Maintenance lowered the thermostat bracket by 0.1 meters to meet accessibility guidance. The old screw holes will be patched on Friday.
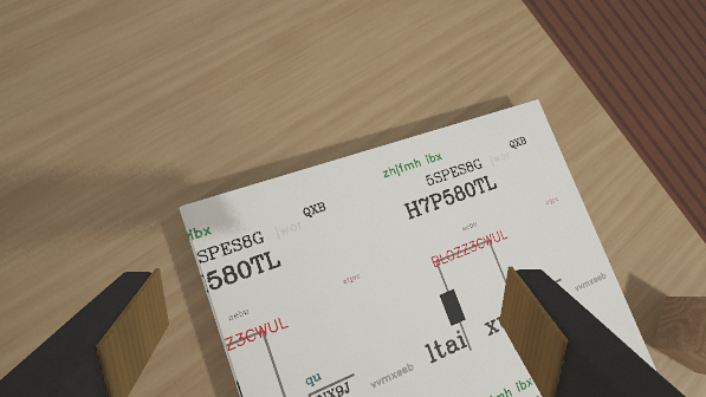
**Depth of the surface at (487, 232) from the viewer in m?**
0.188 meters

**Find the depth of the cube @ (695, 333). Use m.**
0.192 meters

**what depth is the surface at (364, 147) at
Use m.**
0.194 meters

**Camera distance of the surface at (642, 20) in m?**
1.283 meters

